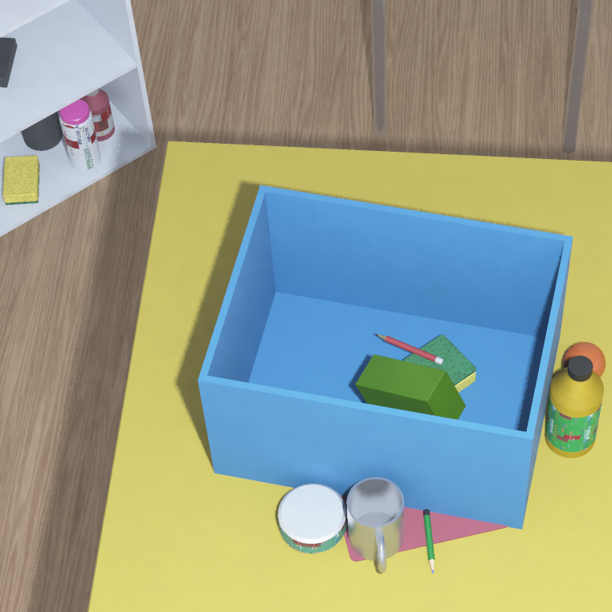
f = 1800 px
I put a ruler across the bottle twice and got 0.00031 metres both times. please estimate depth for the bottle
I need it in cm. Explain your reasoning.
0.00031 metres can't be right, so I'll go by the picture.
True span: about 6.4 cm
Endpoints: (549, 403), (600, 410)
Span in the image = sqrt((600 - 549)^2 + (410 - 403)^2) = 51 px
Depth = focal length * true span / span in the image = 1800 * 6.4 / 51 = 225.9 cm
